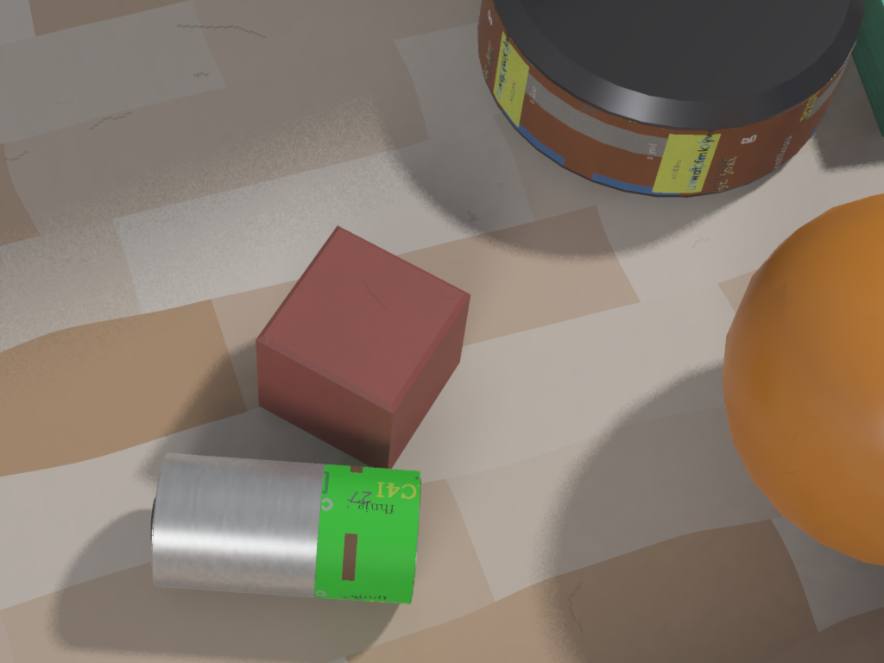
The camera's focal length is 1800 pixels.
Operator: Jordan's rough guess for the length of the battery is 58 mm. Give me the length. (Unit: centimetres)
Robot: 5
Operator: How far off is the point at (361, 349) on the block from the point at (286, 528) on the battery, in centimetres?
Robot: 3.8
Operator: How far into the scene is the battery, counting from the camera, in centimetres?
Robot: 33.8
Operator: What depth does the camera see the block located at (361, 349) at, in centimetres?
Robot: 35.1
